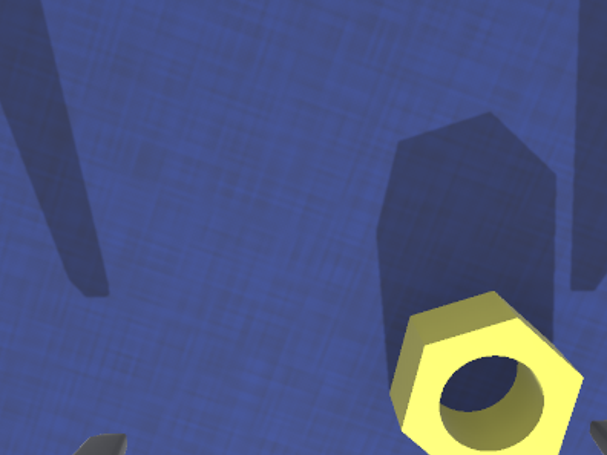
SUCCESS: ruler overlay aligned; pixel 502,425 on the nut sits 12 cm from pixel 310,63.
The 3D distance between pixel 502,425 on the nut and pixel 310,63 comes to 12 cm.
